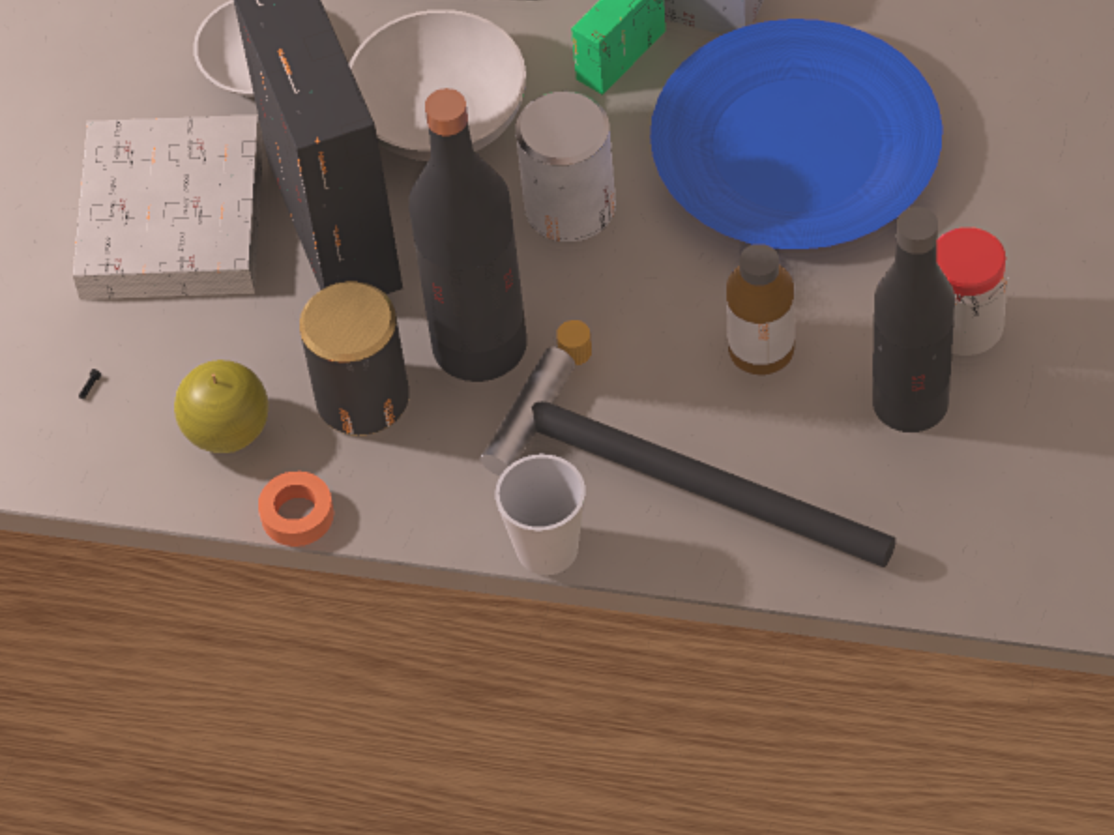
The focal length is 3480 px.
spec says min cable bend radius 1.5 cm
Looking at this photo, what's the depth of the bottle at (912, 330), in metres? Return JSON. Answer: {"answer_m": 2.58}
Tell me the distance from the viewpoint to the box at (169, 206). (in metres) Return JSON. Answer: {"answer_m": 2.8}
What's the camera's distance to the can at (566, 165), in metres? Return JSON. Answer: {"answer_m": 2.72}
